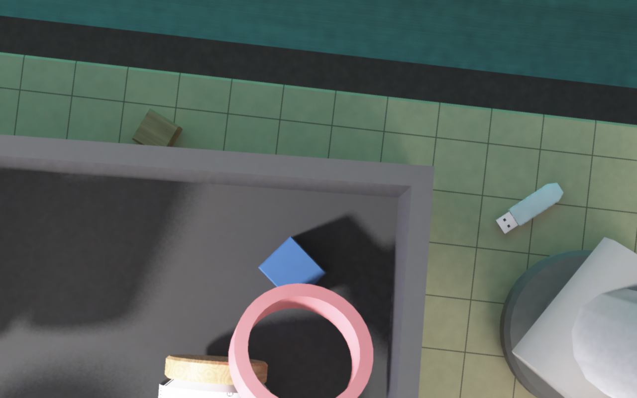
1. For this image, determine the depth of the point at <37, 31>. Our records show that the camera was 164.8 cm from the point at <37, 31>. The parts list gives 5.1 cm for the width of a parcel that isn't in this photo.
164.8 cm.
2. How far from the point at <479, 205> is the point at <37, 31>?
71.7 cm.
